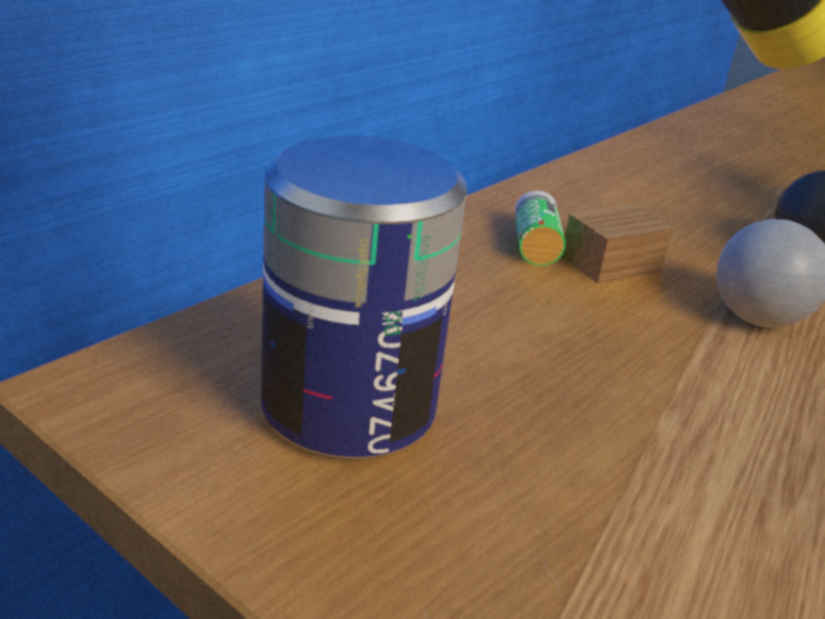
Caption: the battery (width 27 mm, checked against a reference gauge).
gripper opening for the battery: 27 mm
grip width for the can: 77 mm
